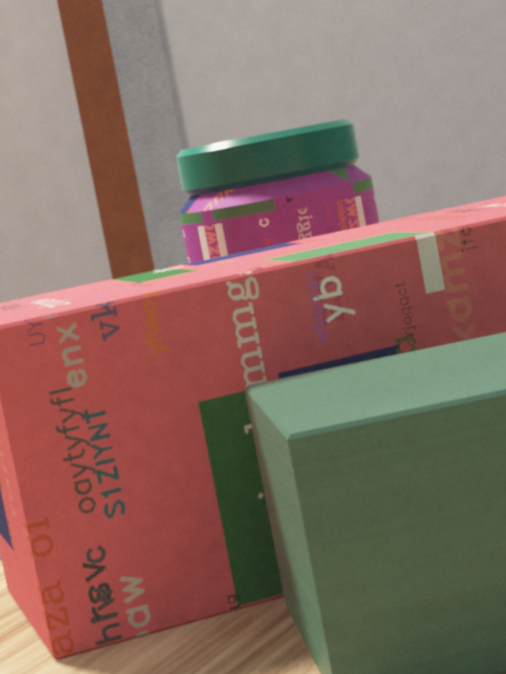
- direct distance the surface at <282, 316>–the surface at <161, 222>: 2.365 m
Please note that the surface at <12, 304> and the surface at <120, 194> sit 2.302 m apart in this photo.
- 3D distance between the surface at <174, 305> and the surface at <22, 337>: 0.033 m
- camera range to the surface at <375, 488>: 0.264 m
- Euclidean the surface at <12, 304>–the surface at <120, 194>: 2.302 m
